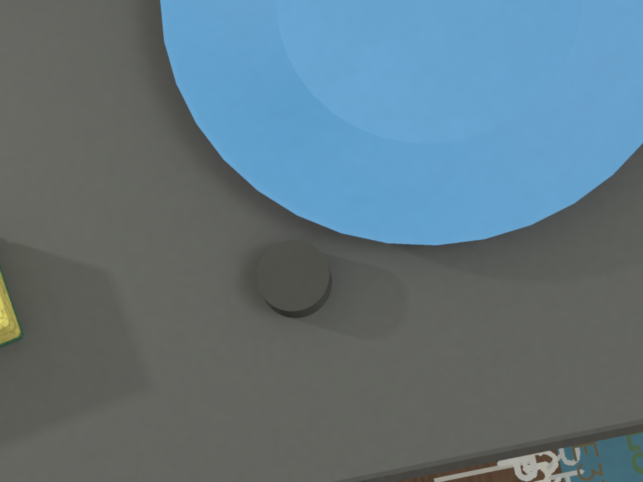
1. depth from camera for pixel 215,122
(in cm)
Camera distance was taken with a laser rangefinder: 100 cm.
100 cm.
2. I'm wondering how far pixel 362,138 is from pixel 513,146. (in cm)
7 cm.
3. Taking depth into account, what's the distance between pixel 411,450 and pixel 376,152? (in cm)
14 cm.
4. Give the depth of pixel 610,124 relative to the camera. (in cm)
99 cm.
